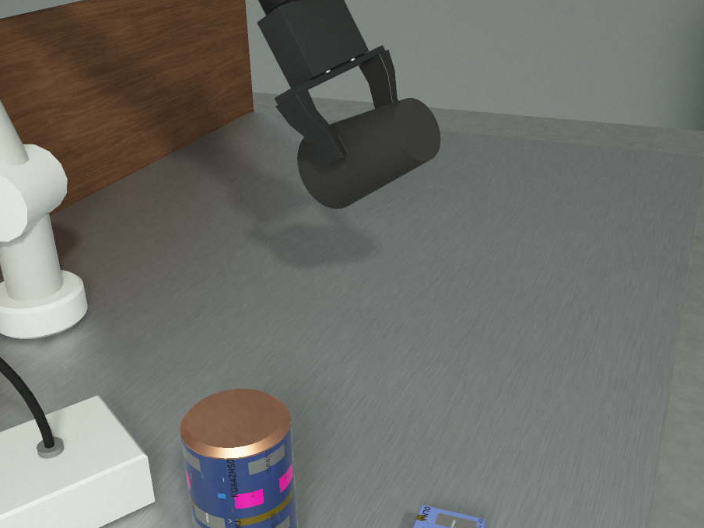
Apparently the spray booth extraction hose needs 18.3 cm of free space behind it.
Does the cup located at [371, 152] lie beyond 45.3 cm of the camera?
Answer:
yep
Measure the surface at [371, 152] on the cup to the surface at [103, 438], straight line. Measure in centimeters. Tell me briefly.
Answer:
30.4 cm or so.
